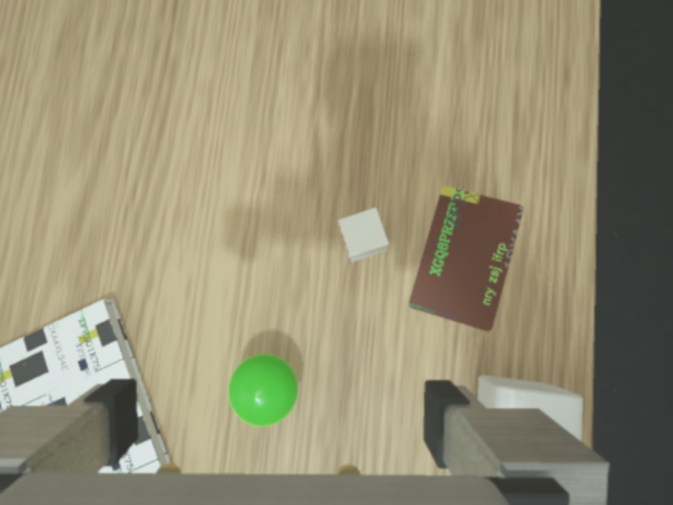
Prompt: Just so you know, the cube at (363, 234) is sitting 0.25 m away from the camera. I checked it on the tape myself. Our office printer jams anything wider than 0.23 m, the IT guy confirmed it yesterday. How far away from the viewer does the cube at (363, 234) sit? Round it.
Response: 0.25 m

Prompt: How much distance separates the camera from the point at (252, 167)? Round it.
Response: 0.29 m

